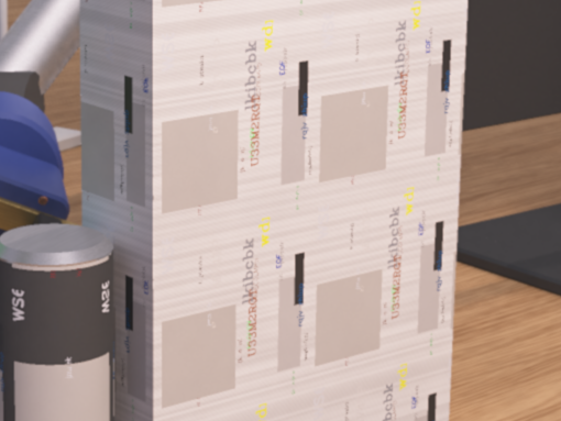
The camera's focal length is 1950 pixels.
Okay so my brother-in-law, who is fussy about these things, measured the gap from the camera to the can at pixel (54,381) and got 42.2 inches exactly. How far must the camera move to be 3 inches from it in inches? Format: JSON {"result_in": 39.2}
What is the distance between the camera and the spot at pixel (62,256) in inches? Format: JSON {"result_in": 41.6}
